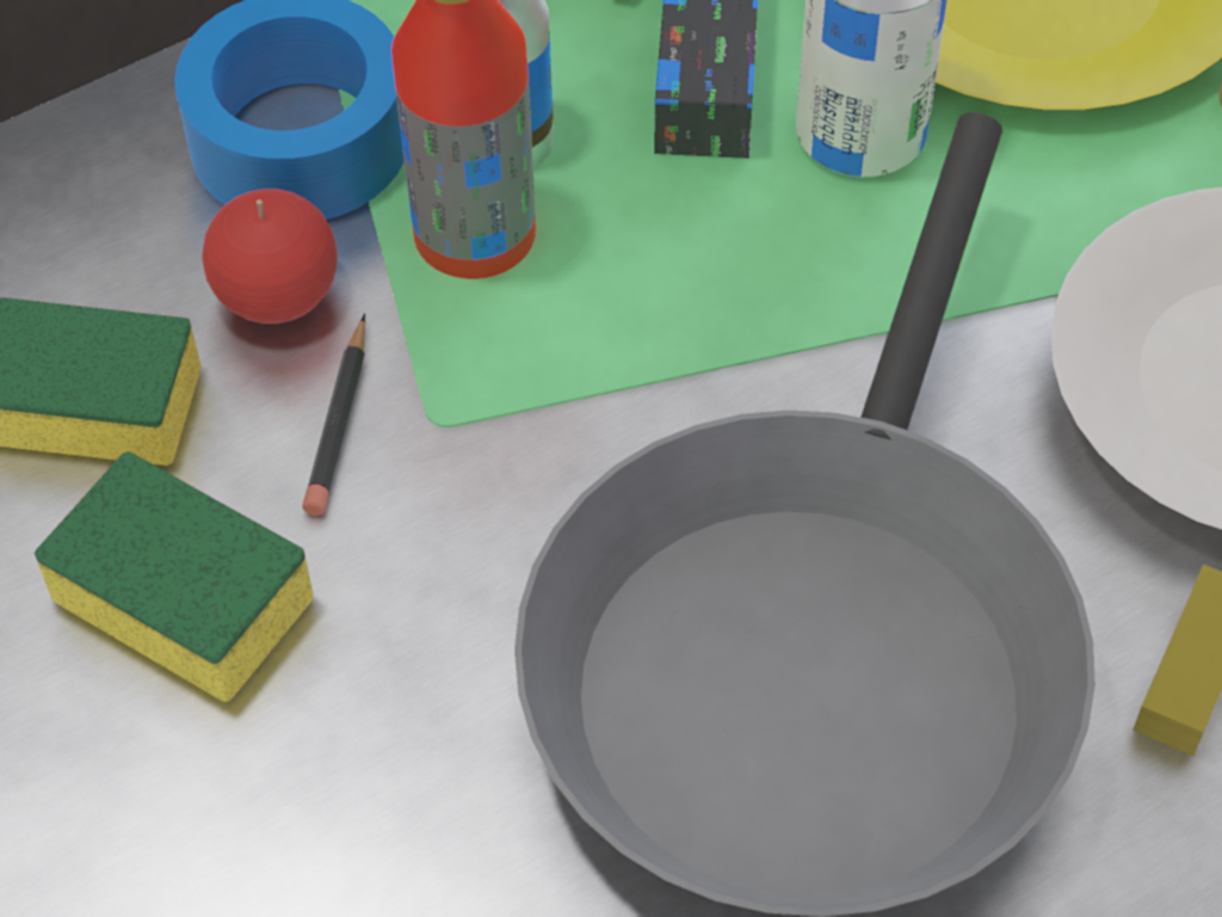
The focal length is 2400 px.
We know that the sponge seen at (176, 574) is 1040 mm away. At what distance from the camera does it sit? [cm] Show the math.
Depth ≈ 104.0 cm (your figure)
There's nothing to calculate: the depth is 104.0 cm.
